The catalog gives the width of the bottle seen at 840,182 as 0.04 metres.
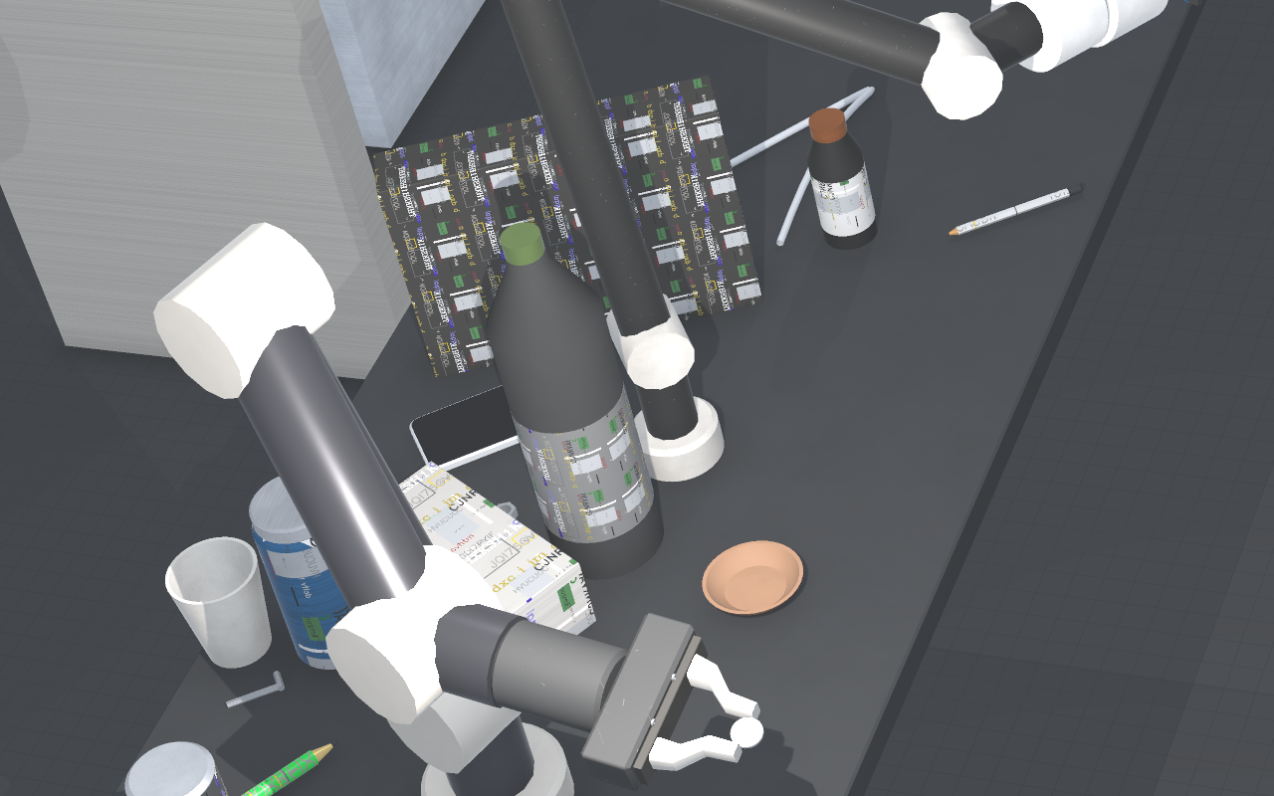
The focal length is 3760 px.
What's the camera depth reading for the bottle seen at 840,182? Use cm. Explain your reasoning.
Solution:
Actual size ≈ 4.0 cm (as stated)
Edges: (813, 184), (866, 172)
Apparent size = √((866 − 813)² + (184 − 172)²) = 54 px
Distance = focal length × actual size / apparent size = 3760 × 4.0 / 54 = 278.5 cm
